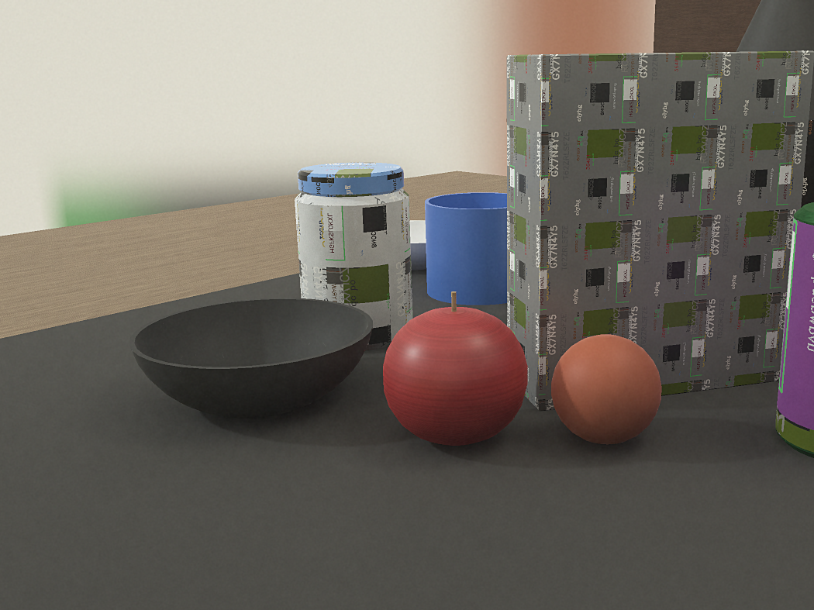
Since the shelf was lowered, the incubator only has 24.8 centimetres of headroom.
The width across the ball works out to 5.5 centimetres.
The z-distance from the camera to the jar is 58.9 centimetres.
